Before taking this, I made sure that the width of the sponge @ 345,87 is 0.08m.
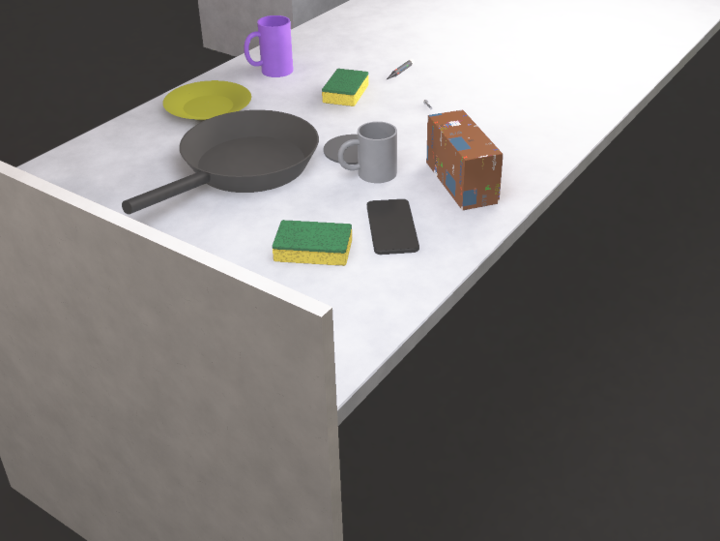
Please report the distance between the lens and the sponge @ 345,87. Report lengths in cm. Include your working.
True size = 8.0 cm (from the question)
Edge pixels: (325, 85), (364, 89)
Apparent size = √((364 - 325)² + (89 - 85)²) = 39 px
Focal length ≈ 900 px
Distance = focal length × true size / apparent size = 900 × 8.0 / 39 = 184.6 cm
